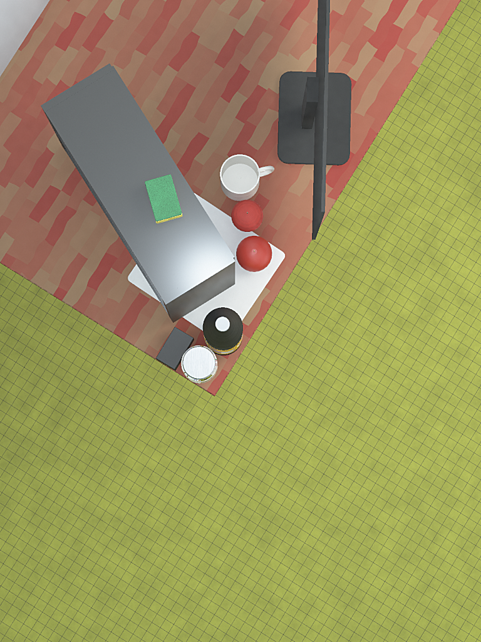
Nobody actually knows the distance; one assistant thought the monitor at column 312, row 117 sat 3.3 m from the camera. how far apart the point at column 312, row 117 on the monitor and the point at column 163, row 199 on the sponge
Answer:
roughly 0.5 m
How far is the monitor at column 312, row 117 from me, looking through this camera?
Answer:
roughly 3.55 m
